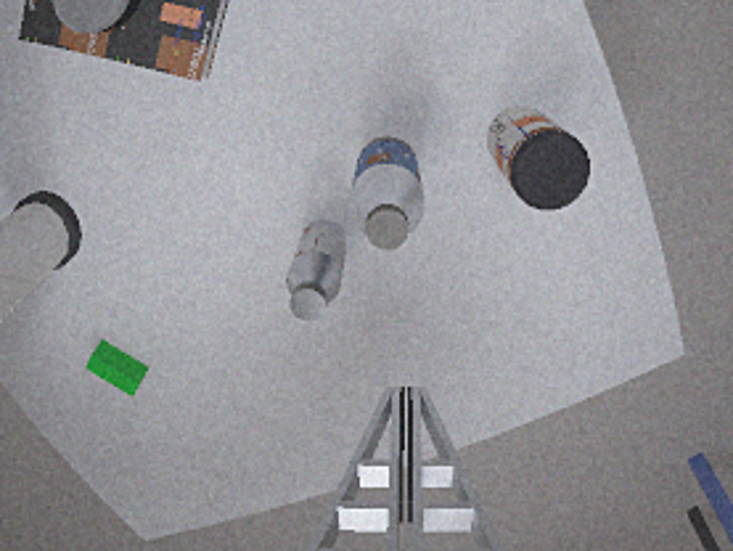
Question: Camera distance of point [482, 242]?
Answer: 578 millimeters

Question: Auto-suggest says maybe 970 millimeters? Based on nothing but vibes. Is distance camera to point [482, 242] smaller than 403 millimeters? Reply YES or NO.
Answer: NO

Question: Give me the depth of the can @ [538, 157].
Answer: 414 millimeters

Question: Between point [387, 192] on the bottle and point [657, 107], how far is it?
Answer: 1028 millimeters

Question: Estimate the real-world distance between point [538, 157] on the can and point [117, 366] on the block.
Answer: 518 millimeters

